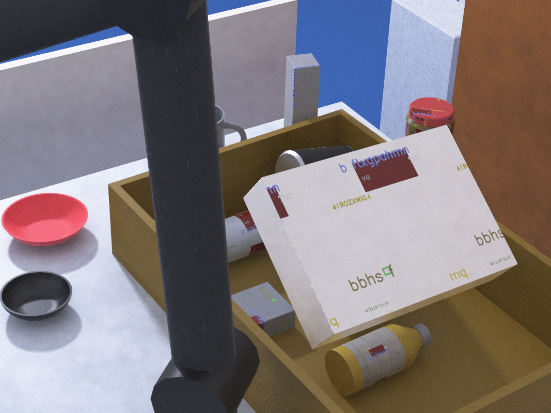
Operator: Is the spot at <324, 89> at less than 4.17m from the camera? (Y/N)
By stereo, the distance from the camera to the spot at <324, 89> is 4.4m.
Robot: N
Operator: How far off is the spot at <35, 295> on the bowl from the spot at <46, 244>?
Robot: around 0.11m
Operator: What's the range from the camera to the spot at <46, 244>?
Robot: around 1.97m
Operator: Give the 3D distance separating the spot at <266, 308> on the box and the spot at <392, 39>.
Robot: around 2.22m
